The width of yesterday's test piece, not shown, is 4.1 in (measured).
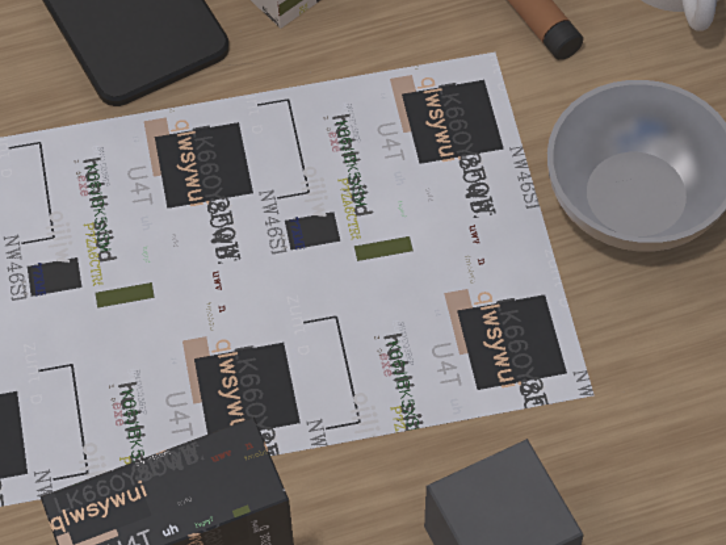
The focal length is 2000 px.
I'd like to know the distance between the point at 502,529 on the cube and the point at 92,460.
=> 8.2 in
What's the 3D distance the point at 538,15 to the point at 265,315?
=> 8.9 in
